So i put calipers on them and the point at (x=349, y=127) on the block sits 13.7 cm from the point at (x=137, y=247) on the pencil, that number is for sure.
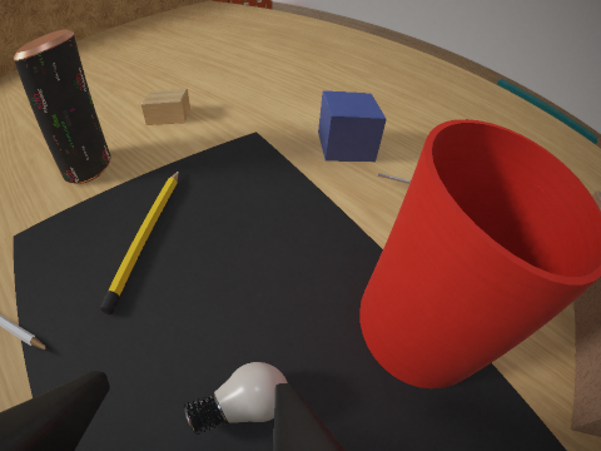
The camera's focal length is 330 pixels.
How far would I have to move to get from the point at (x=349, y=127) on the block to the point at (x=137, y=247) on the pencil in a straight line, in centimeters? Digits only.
13.7
